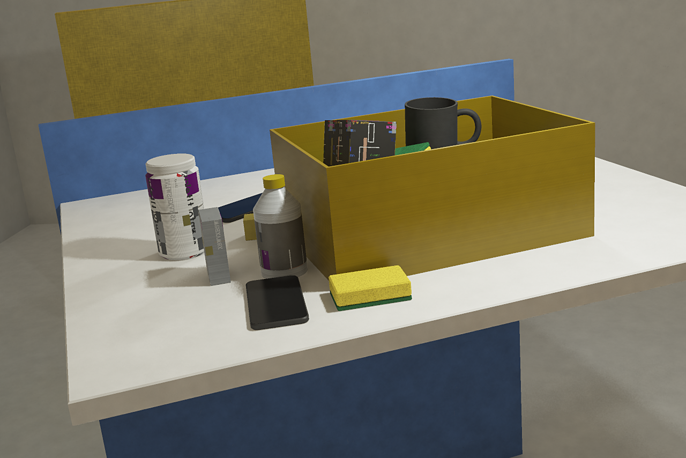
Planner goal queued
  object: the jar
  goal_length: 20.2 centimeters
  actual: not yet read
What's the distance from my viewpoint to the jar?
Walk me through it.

Real span ~ 16.3 cm
Opposite edges: (168, 154), (186, 259)
Span in the image = sqrt((186 - 168)**2 + (259 - 154)**2) = 107 px
Focal length ~ 830 px
Distance from the camera = focal length * real span / span in the image = 830 * 16.3 / 107 = 126.4 cm
